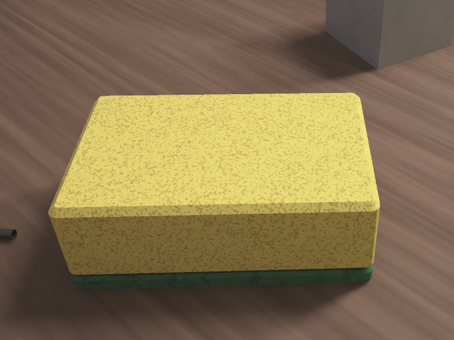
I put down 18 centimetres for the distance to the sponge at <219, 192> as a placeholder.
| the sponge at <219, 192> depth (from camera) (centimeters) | 17.2 |
